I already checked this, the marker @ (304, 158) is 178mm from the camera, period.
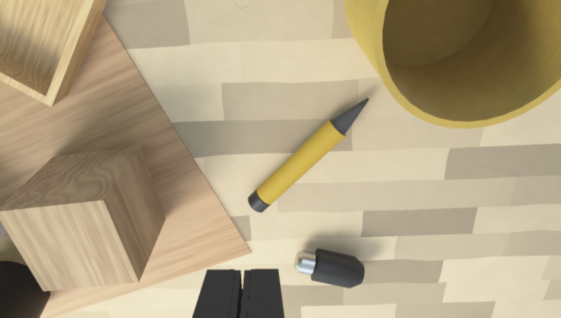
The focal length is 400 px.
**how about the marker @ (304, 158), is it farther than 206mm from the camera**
no

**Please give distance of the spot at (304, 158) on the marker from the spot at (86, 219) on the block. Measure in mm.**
92mm

